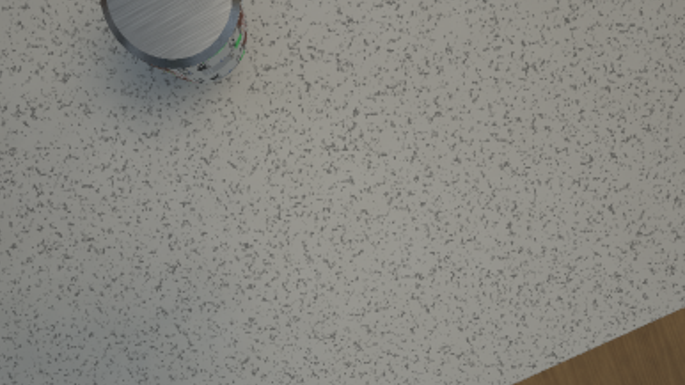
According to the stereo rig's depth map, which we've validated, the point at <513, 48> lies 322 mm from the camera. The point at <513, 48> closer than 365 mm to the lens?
Yes.
